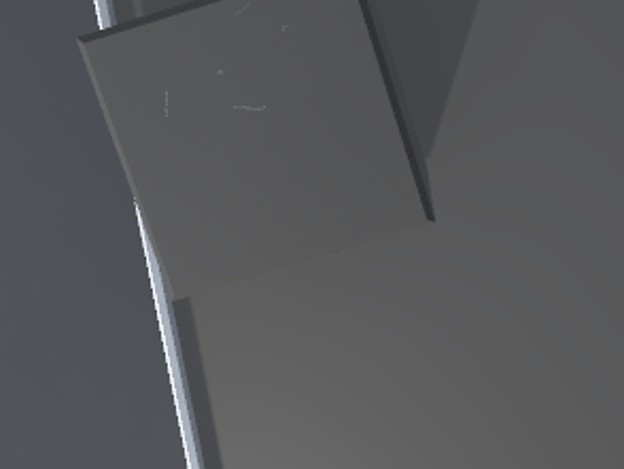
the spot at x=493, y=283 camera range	25 cm
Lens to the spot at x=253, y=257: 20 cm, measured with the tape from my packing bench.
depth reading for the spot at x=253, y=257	20 cm
